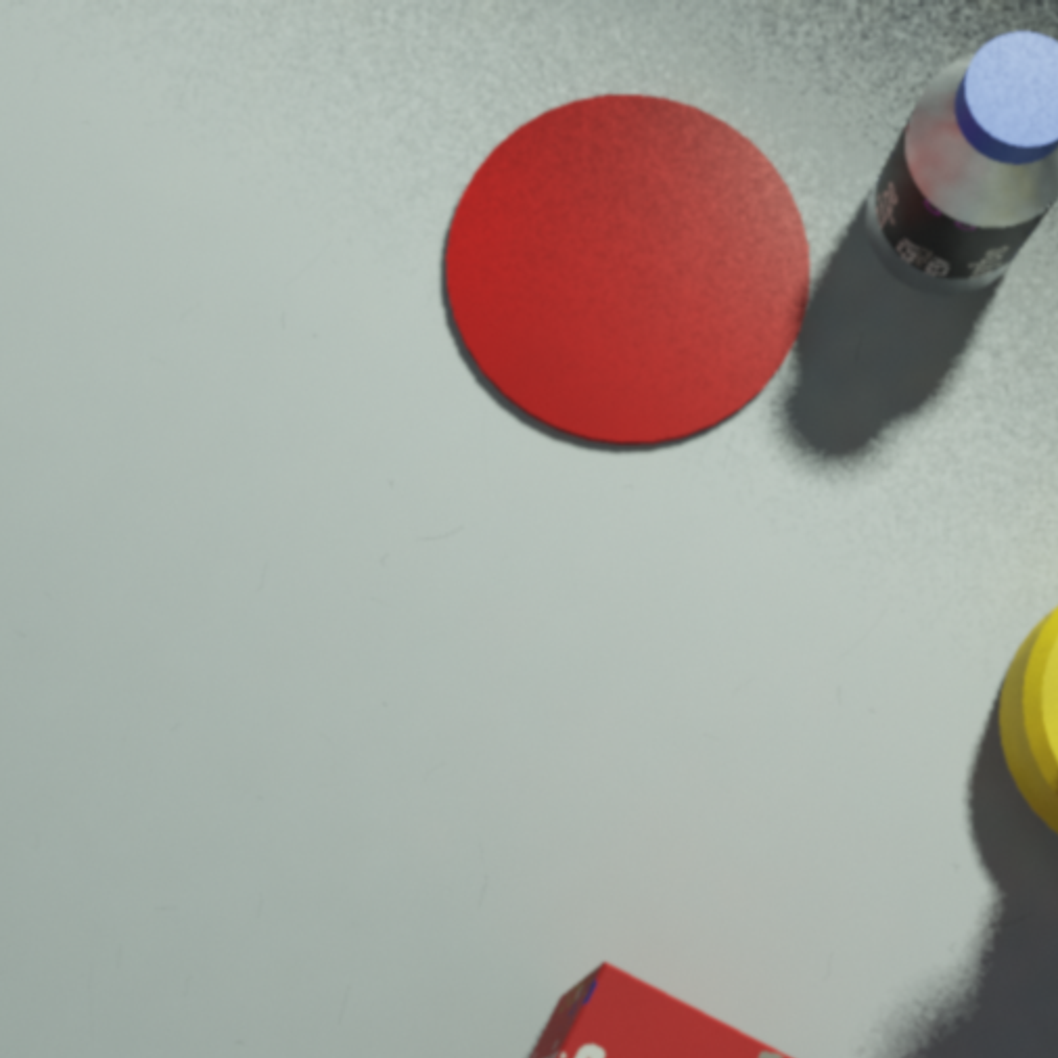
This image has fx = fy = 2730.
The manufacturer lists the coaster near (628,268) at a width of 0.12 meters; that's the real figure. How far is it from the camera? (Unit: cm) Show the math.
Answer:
Real size = 12.0 cm (your figure)
Endpoints: (448, 269), (810, 269)
Apparent size = 810 - 448 = 362 px
Depth = focal length * real size / apparent size = 2730 * 12.0 / 362 = 90.5 cm
